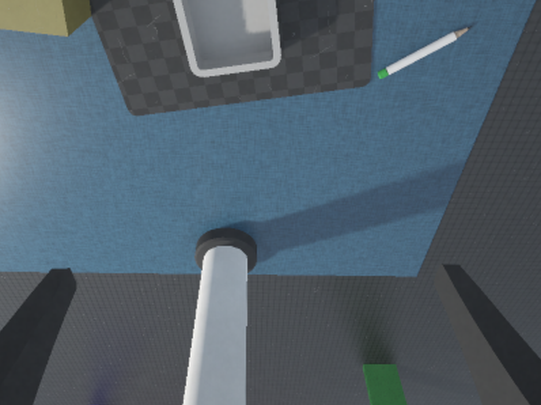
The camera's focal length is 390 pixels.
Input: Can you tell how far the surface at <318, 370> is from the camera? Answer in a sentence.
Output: The depth is 243.1 cm.
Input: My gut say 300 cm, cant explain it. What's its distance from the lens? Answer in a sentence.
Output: The surface at <318, 370> sits about 243.1 cm away.
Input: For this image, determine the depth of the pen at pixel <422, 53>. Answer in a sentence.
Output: The pen at pixel <422, 53> sits about 38 cm away.
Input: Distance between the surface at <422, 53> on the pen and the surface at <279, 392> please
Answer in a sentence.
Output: That's roughly 263.2 cm.
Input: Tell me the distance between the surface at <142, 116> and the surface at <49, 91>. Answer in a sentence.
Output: That's roughly 9.9 cm.
